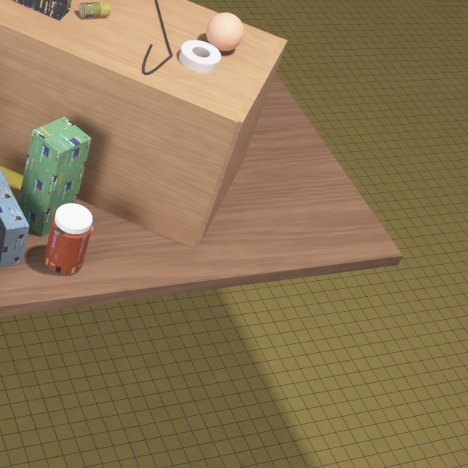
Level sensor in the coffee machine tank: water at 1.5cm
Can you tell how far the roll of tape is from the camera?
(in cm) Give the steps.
Physical size ~ 6.9 cm
Opposite edges: (180, 50), (218, 63)
Size in pixels = sqrt((218 - 180)**2 + (63 - 50)**2) = 40 px
Focal length ~ 1070 px
Distance from the camera = focal length * physical size / size in pixels = 1070 * 6.9 / 40 = 184.6 cm
